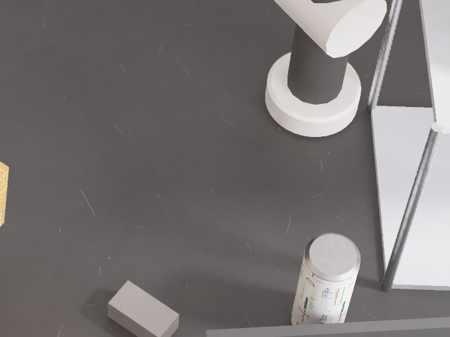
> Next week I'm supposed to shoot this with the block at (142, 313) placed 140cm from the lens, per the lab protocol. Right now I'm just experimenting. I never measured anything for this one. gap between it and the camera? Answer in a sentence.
That's 133cm.
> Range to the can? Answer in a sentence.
It's 124cm away.
